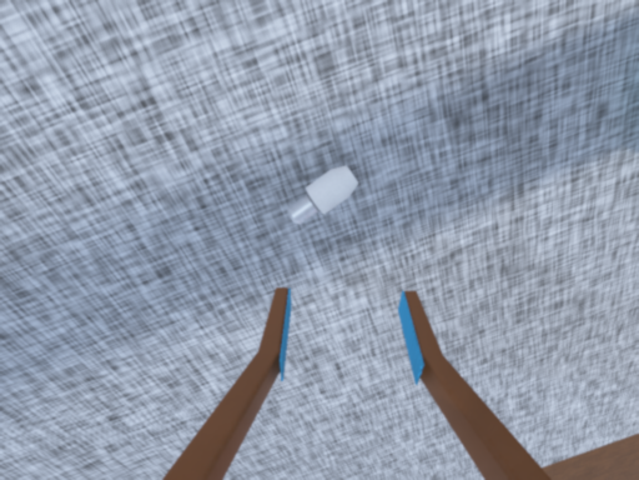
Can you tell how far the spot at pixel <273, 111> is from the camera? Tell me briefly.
Roughly 14.6 cm from the viewpoint.
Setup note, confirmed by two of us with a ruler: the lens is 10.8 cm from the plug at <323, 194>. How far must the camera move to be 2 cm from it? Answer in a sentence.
Going by the figure you gave, it's 8.8 cm.
